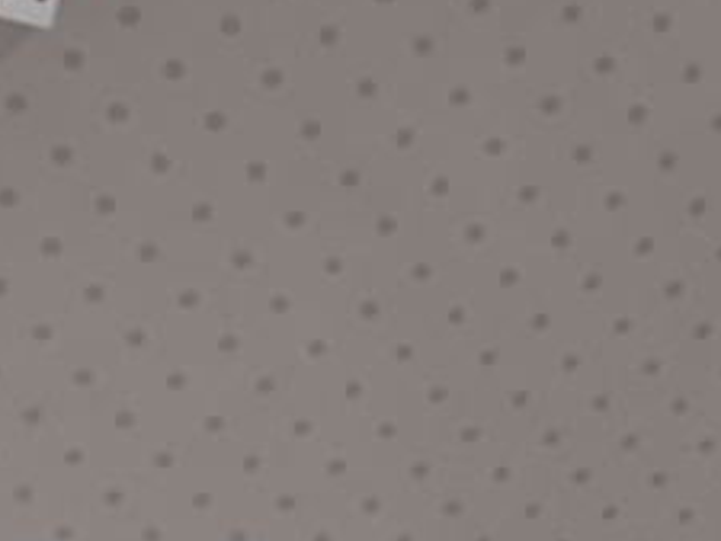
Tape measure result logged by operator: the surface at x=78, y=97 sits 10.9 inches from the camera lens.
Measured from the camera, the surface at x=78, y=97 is 10.9 inches away.
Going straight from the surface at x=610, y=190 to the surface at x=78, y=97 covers 4.1 inches.
